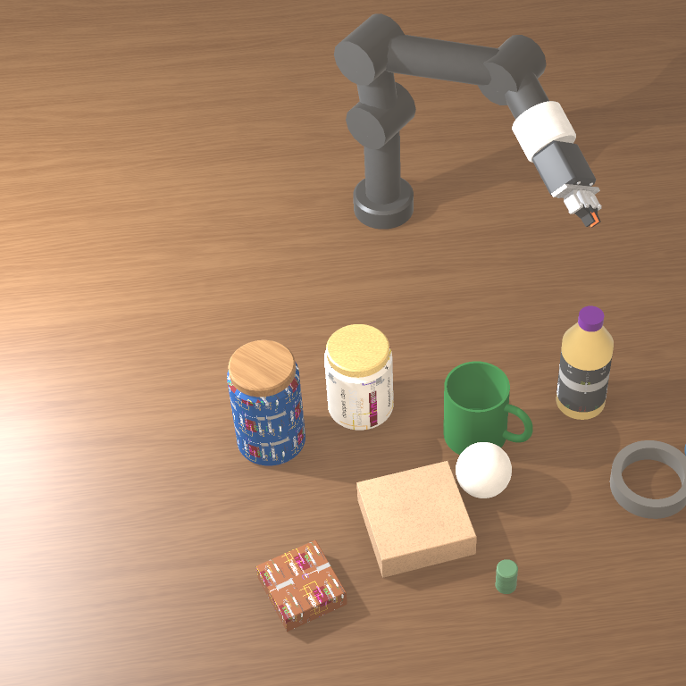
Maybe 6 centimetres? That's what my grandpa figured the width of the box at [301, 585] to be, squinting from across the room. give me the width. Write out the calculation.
Depth ≈ 164.2 cm
Opposite edges: (270, 599), (332, 571)
Span in the image = √((332 − 270)² + (599 − 571)²) = 68 px
Focal length ≈ 1460 px
Actual span = depth × span in the image / focal length = 164.2 × 68 / 1460 = 7.6 cm
